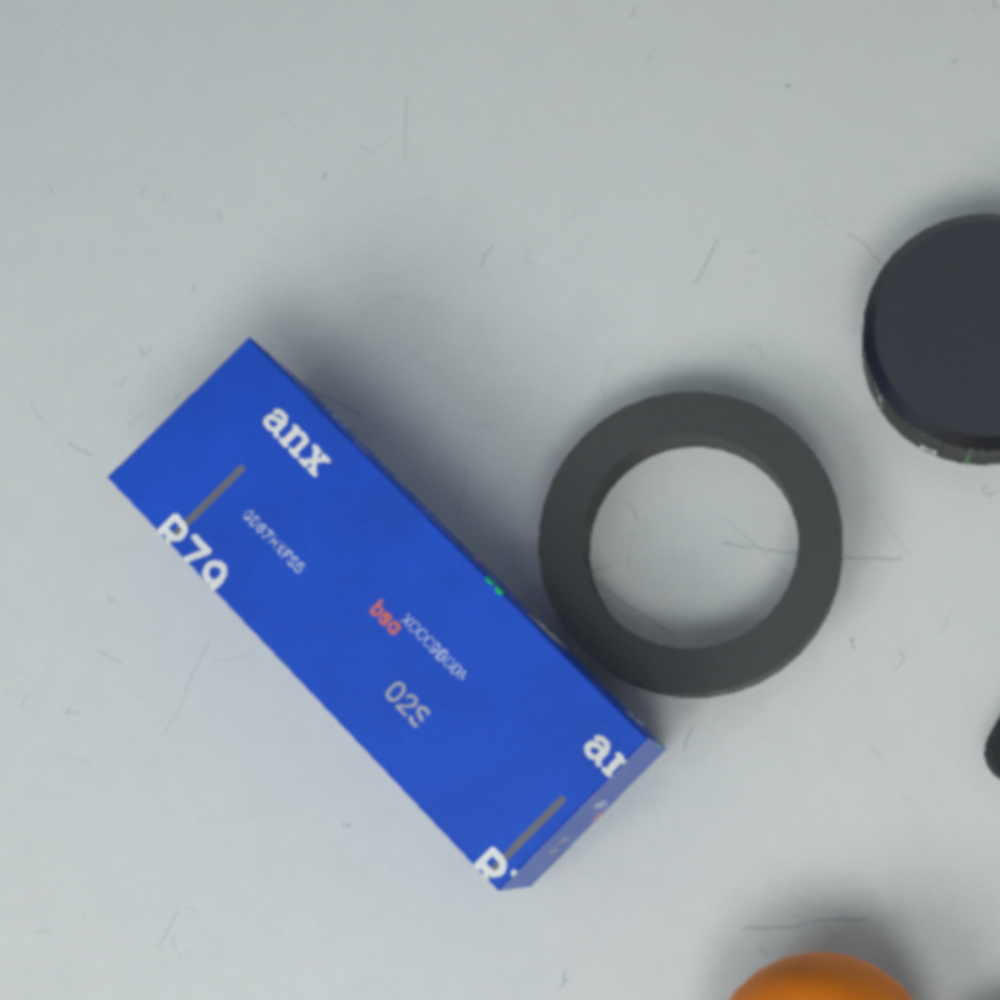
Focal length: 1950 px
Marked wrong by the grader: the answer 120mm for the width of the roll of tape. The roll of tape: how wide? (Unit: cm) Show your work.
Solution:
Depth ≈ 68.1 cm
Edges: (539, 544), (842, 544)
Size in pixels = 842 - 539 = 303 px
Real size = depth · size in pixels / focal length = 68.1 · 303 / 1950 = 10.6 cm
